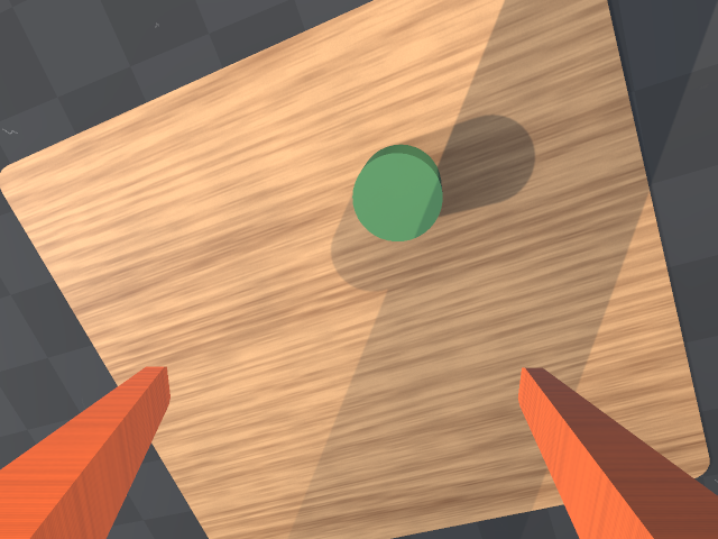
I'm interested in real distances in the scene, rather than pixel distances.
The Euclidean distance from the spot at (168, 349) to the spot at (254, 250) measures 4 inches.
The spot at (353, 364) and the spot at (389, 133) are 6 inches apart.
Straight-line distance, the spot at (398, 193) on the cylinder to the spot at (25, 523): 9 inches.
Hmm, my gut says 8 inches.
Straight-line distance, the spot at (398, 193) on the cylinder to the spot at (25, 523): 9 inches.
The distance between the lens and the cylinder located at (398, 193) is 11 inches.
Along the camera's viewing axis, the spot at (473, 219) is 12 inches out.
